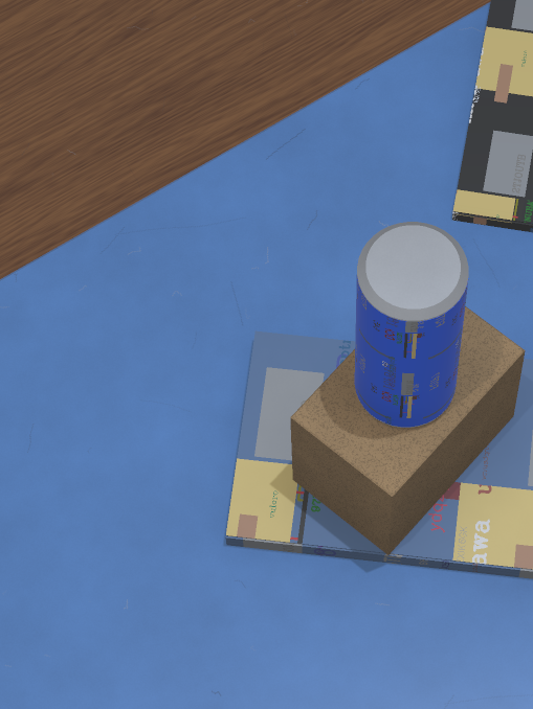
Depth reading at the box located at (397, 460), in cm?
Approx. 120.6 centimeters
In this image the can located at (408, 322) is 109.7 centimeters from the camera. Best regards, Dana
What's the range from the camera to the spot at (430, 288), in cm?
Approx. 109.8 centimeters
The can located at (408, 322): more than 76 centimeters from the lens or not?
Yes
